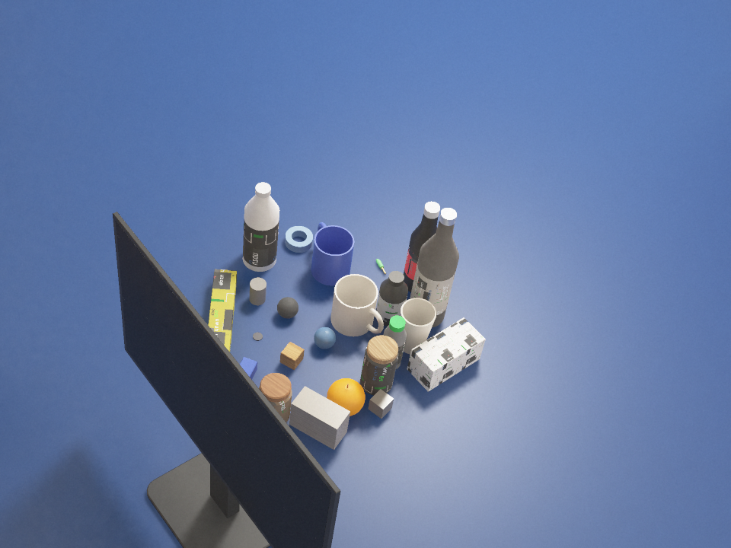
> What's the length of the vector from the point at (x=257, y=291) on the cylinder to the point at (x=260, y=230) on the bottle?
0.4 ft
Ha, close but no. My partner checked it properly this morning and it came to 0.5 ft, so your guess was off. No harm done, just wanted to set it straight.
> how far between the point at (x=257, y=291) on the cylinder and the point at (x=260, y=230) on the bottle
It comes to 0.5 ft.
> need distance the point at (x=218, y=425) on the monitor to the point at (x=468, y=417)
Straight line: 2.5 ft.
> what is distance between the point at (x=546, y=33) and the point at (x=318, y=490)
Straight line: 7.3 ft.
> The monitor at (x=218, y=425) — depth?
That's 7.8 ft.
